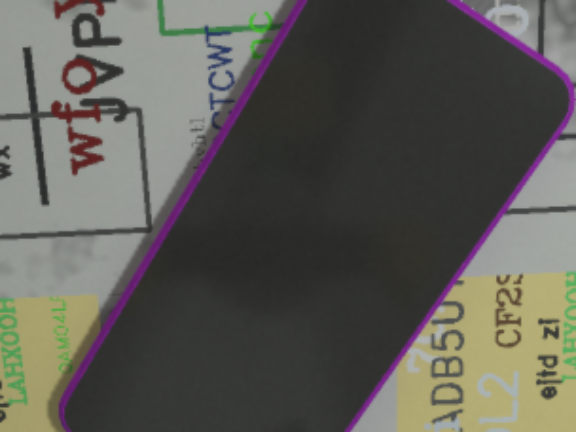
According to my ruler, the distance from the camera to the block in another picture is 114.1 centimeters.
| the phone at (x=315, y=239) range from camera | 17.2 centimeters |
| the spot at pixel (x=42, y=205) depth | 17.6 centimeters |
